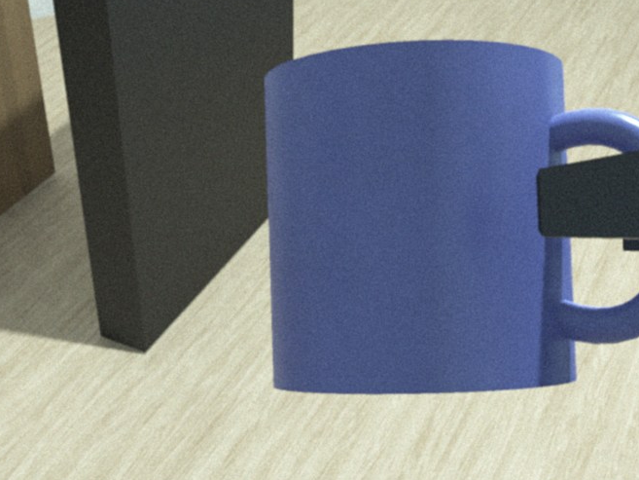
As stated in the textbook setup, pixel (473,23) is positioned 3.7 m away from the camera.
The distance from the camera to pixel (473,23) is 3.7 m.
